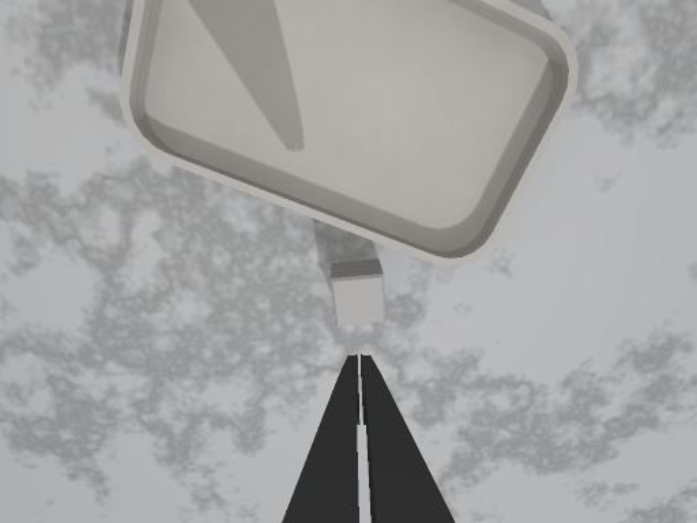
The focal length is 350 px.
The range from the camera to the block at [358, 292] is 156 mm.
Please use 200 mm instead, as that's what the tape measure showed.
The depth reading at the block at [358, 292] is 200 mm.
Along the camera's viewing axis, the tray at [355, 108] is 194 mm out.
